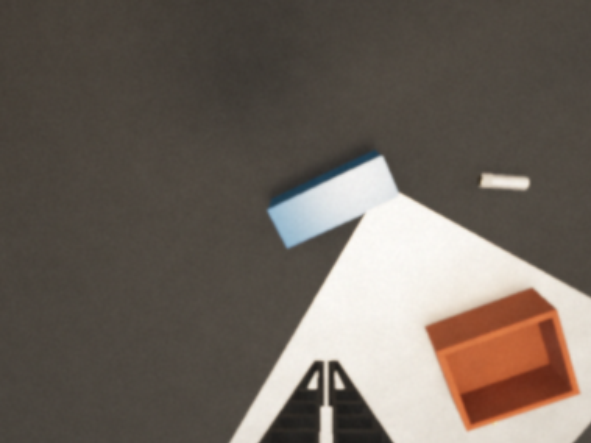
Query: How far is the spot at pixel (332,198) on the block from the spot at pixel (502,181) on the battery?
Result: 7.4 inches
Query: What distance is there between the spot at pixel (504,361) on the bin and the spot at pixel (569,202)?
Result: 8.2 inches
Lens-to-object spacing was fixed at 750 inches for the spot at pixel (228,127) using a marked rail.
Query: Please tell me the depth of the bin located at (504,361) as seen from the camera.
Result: 22.1 inches
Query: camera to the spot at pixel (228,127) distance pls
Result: Roughly 19.7 inches. The 750 inches figure must have the wrong number or unit.
